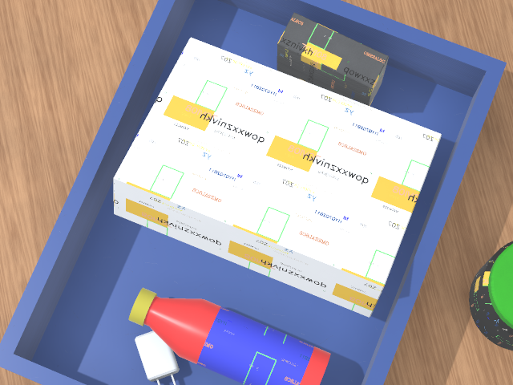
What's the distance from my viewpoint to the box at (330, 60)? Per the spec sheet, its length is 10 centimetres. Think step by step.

Real size = 10.0 cm (your figure)
Endpoints: (280, 38), (380, 85)
Apparent size = √((380 − 280)² + (85 − 38)²) = 110 px
Focal length ≈ 1190 px
Depth = focal length × real size ÷ apparent size = 1190 × 10.0 ÷ 110 = 108.2 cm
